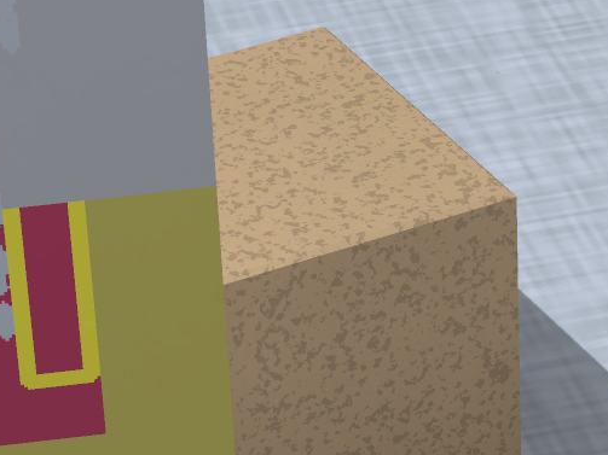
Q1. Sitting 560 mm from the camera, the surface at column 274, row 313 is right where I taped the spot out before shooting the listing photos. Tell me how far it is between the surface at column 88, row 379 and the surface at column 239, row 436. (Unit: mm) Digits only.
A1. 181

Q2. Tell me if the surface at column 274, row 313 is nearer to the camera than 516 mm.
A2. Nope

